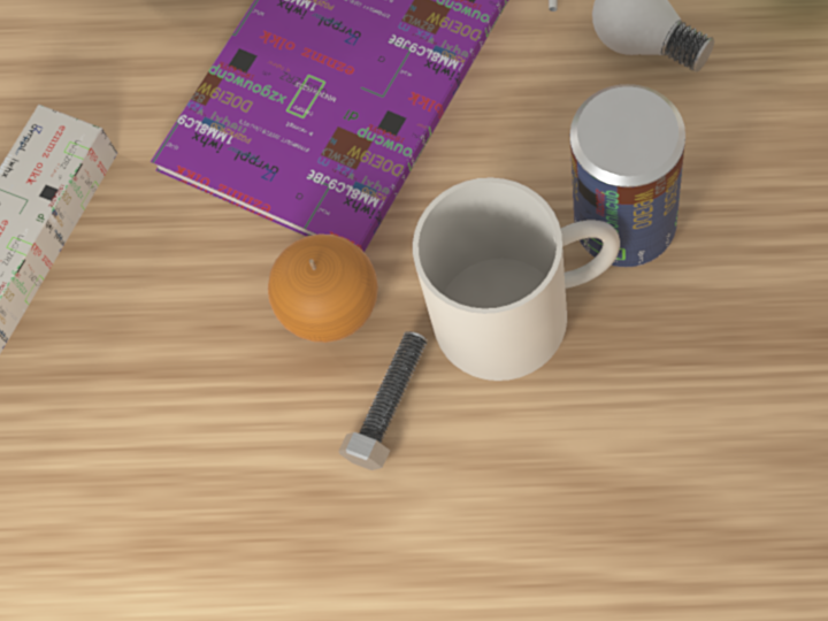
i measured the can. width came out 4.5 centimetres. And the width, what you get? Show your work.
Actual size = 4.5 cm, as given
There's nothing to calculate: the width is 4.5 cm.
